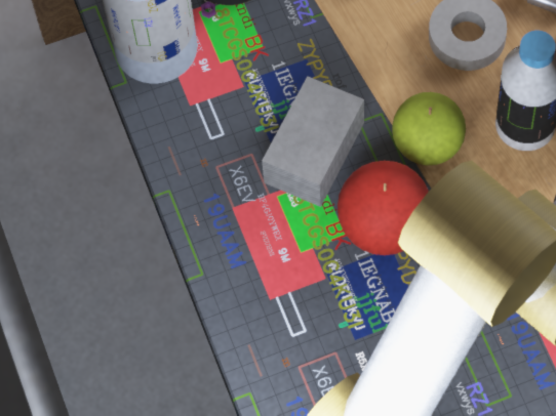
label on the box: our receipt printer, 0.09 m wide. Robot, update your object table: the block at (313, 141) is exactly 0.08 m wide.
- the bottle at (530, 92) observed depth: 2.15 m
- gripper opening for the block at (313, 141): 0.08 m
